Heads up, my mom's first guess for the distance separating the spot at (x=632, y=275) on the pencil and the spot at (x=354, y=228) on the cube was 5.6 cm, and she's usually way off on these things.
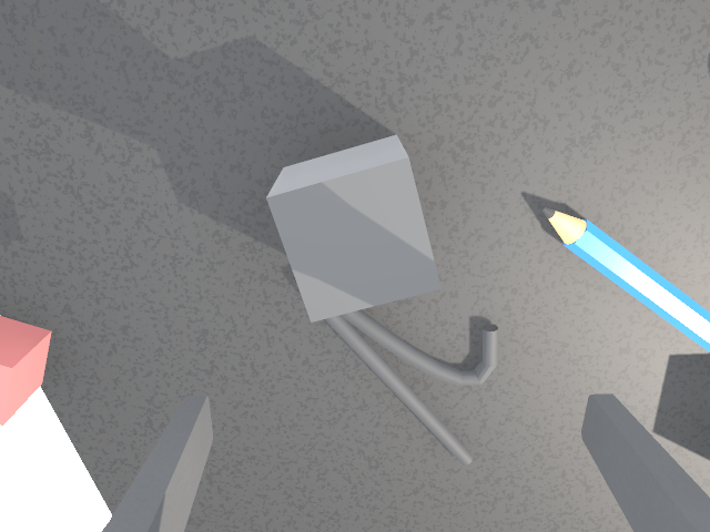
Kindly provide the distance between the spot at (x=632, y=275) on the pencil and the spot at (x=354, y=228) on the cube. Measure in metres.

0.094 m.

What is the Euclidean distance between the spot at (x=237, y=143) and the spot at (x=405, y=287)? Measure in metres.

0.067 m.

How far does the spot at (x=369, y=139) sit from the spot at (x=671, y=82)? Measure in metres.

0.088 m.

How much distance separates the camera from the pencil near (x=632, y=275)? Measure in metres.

0.165 m.

